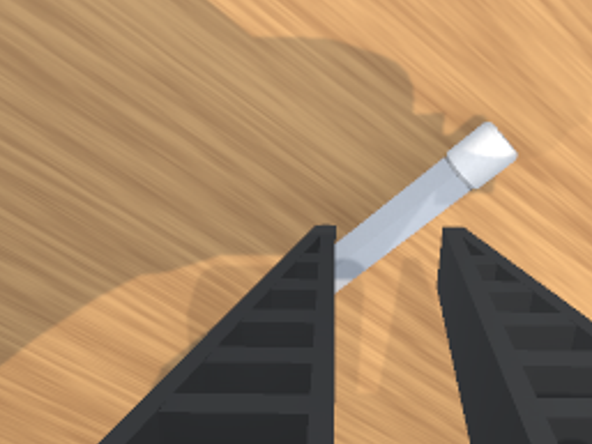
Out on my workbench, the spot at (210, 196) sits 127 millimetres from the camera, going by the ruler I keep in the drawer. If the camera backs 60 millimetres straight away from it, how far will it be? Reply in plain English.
It works out to 187 millimetres.
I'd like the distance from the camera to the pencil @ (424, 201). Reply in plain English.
Depth: 115 millimetres.
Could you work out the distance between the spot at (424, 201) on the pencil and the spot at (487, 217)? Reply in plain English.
It comes to 20 millimetres.
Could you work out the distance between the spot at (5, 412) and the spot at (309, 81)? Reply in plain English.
Straight line: 122 millimetres.
